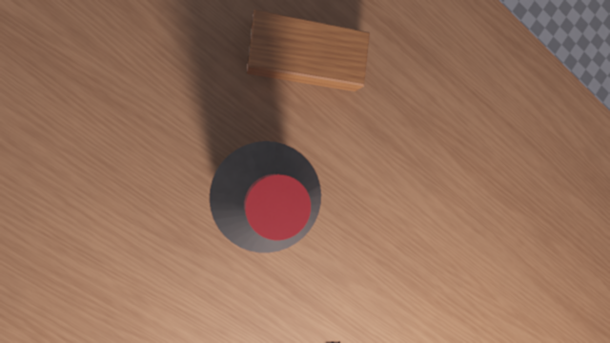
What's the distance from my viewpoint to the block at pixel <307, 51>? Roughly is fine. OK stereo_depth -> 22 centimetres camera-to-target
22 centimetres
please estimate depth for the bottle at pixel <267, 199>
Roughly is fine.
roughly 12 centimetres
